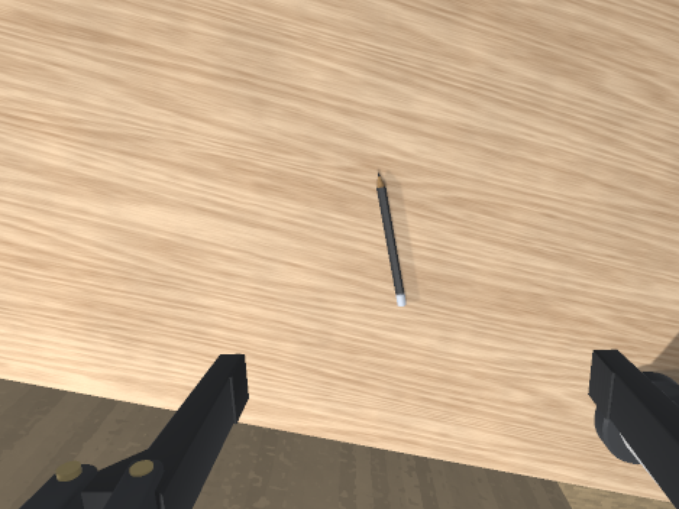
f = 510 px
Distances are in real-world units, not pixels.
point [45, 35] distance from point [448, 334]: 15 inches
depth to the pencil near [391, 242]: 17 inches
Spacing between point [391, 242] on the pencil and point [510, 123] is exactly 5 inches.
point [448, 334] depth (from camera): 17 inches
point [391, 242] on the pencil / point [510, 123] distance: 5 inches
